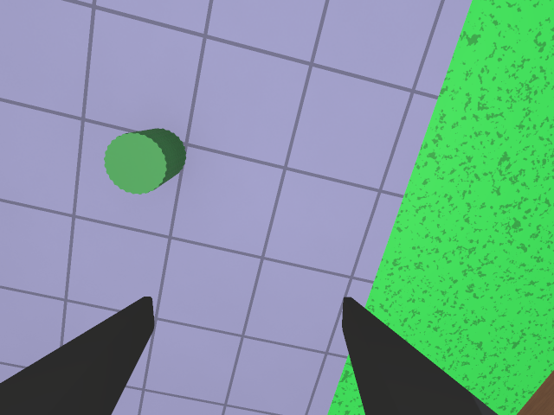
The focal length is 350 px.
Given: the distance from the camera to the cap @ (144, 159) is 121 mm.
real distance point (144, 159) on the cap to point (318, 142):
69 mm.
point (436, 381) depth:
79 mm.
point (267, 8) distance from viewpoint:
135 mm.
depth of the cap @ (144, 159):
121 mm.
